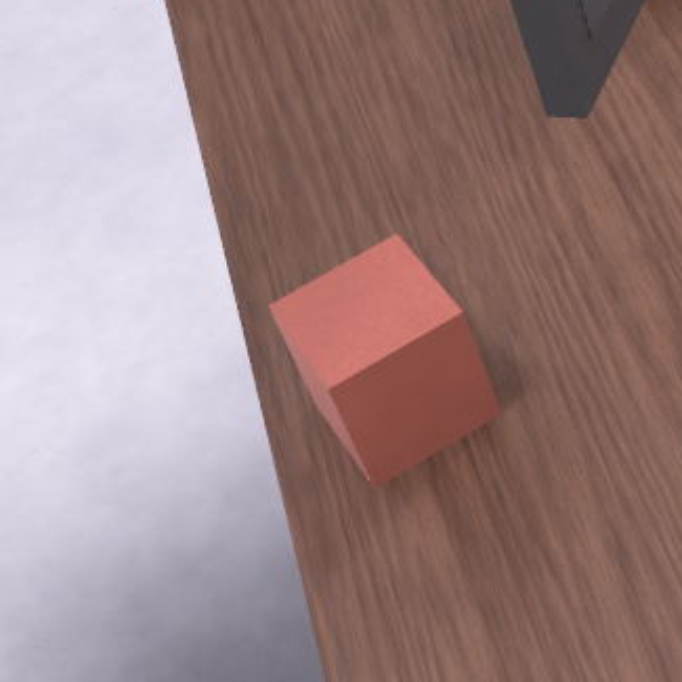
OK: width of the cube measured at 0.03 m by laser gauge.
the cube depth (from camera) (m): 0.339
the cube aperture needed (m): 0.03
